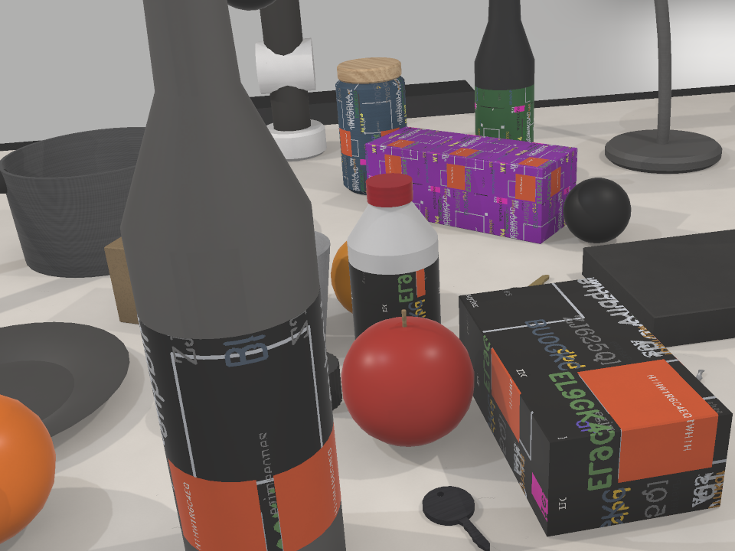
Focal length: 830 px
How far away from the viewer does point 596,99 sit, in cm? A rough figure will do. 513
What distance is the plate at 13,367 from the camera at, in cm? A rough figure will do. 60
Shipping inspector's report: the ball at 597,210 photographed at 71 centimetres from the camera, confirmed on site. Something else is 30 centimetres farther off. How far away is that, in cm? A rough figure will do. 101
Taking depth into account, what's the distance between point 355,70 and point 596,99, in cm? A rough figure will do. 456
